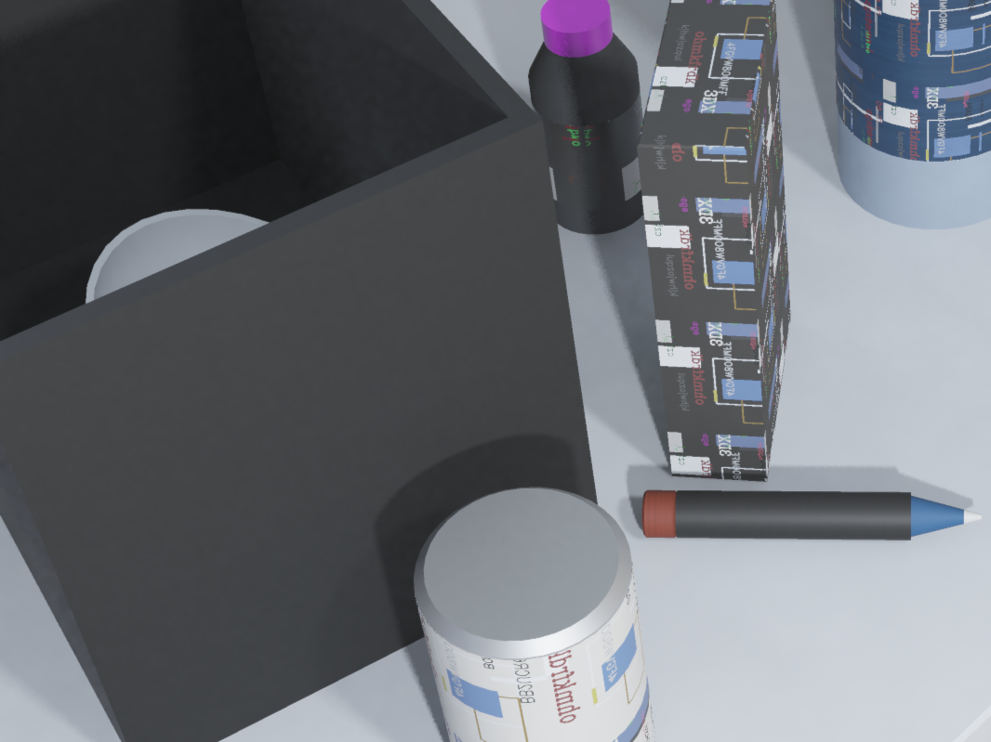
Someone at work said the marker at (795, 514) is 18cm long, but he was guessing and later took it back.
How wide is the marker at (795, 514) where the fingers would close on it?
Around 1.8cm, I'd say.
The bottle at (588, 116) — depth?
It's roughly 100.3cm from the lens.
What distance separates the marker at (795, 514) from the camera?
Depth: 90.5cm.
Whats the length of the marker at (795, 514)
Probably 13.2cm.
